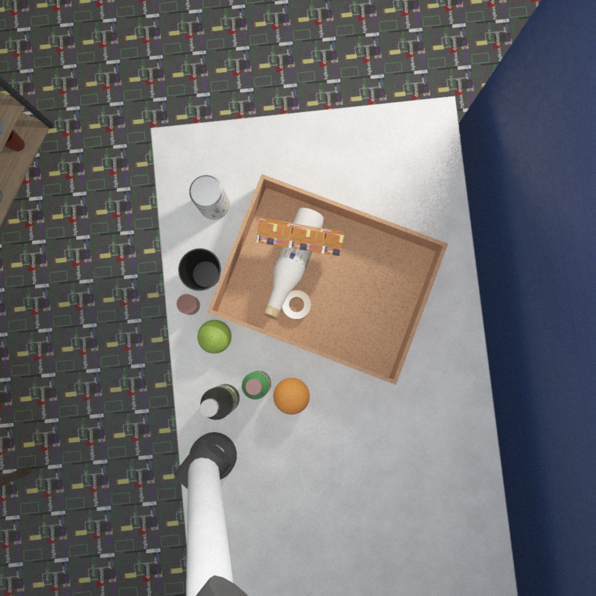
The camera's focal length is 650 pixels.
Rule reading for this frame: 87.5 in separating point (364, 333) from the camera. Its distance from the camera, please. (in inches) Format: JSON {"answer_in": 87.5}
